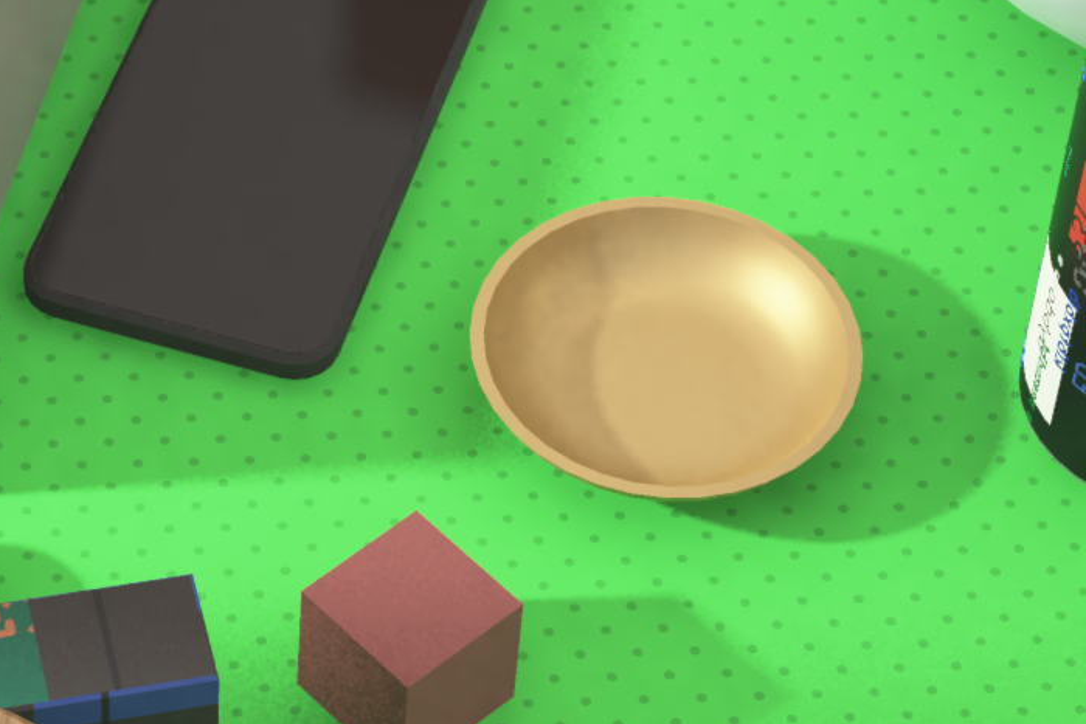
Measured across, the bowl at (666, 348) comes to 8.4 cm.
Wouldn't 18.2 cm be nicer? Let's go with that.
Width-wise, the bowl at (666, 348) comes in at 8.4 cm.
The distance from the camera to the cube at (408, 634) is 95.8 cm.
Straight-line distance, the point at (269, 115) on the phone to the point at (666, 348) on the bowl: 10.8 cm.
